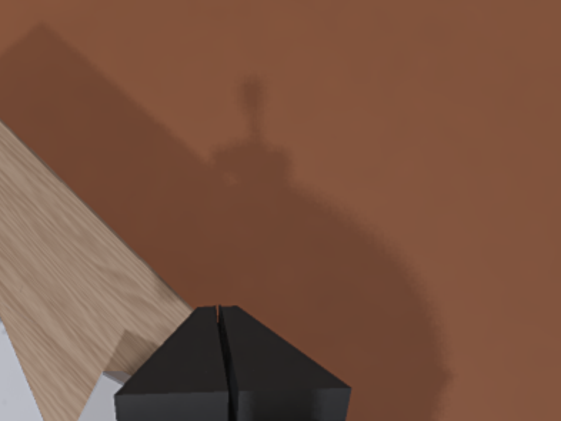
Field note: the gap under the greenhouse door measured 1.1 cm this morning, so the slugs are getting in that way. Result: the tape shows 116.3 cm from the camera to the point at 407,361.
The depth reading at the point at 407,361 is 116.3 cm.
